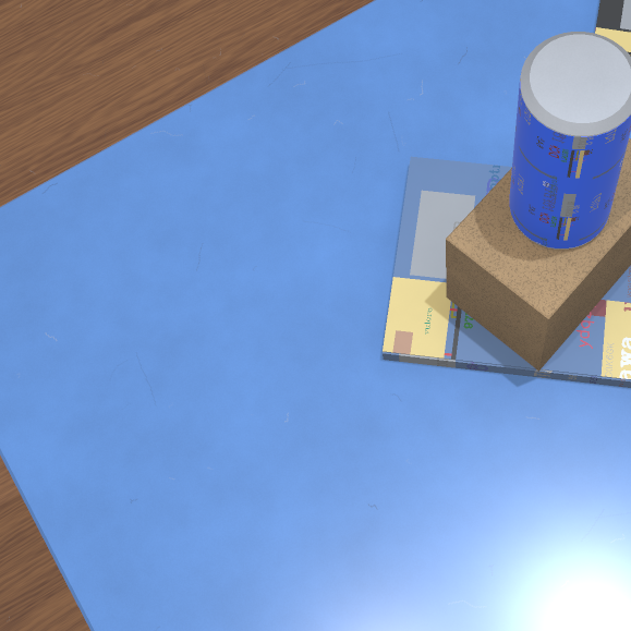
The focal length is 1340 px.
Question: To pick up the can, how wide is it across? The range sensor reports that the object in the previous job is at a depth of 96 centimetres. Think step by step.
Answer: Distance: about 61.2 cm
Opposite edges: (515, 126), (624, 153)
Span in the image = sqrt((624 - 515)^2 + (153 - 126)^2) = 112 px
Real span = distance * span in the image / focal length = 61.2 * 112 / 1340 = 5.1 cm
